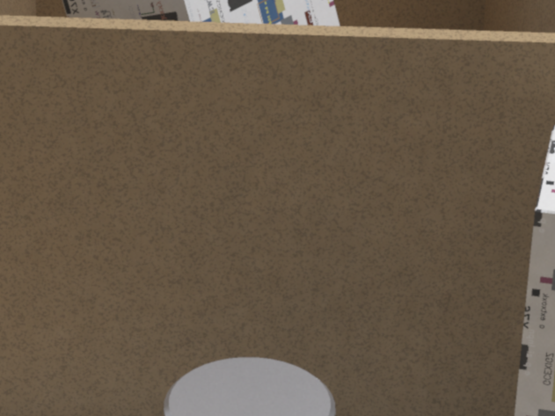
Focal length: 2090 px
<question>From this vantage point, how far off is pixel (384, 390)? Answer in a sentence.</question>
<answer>The range from the camera to pixel (384, 390) is 97.7 centimetres.</answer>
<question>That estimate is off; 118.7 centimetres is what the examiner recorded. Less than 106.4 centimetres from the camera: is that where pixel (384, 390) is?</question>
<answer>No</answer>
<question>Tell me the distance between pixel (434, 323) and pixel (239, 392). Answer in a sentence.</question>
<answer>Pixel (434, 323) and pixel (239, 392) are 17 centimetres apart.</answer>
